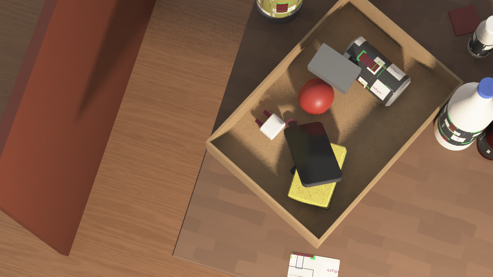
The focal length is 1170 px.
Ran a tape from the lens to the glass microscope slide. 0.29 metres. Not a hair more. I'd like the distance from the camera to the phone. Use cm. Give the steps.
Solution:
Actual size ~ 7.1 cm
Edges: (293, 161), (331, 147)
Size in the image = sqrt((331 - 293)**2 + (161 - 147)**2) = 40 px
Depth = focal length * actual size / size in the image = 1170 * 7.1 / 40 = 207.7 cm
